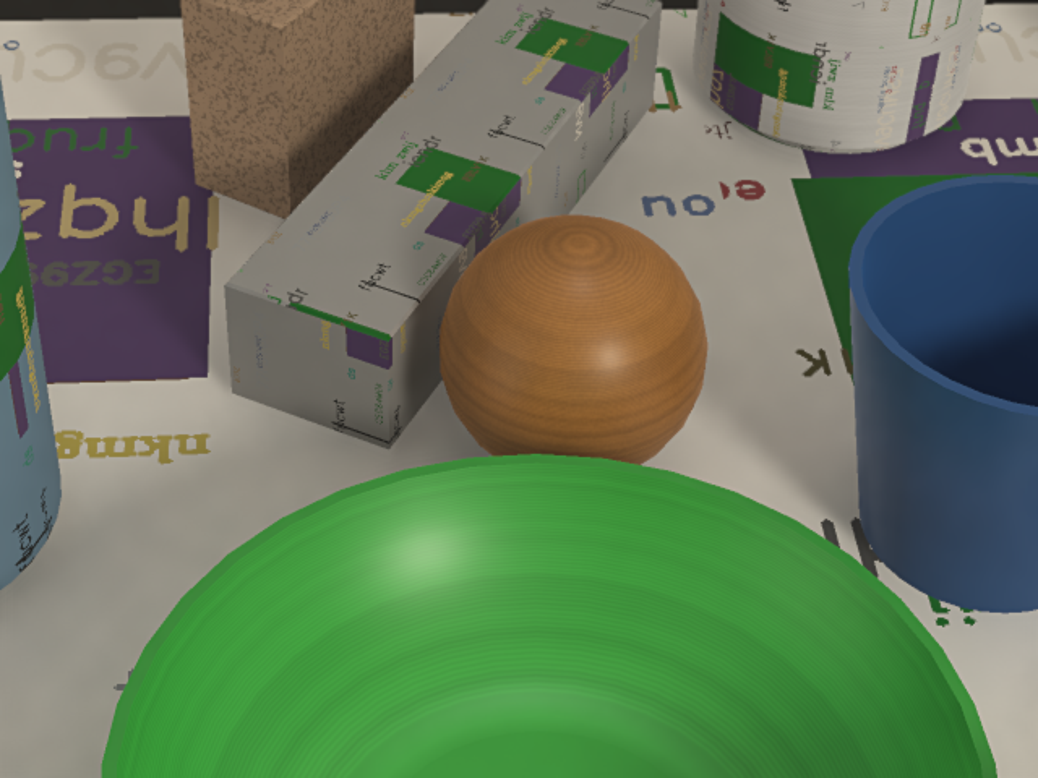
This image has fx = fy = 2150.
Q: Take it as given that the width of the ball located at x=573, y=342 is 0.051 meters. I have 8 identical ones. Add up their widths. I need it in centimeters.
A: 40.8 cm
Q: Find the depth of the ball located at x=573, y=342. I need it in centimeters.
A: ~39.2 cm
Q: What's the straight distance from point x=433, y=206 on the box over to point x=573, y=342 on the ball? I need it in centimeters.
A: ~6.6 cm
